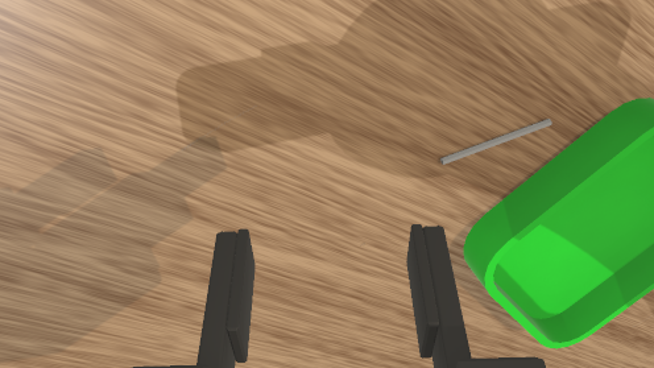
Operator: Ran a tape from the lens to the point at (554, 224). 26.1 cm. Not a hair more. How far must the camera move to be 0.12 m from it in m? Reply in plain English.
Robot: That would be 0.141 m.
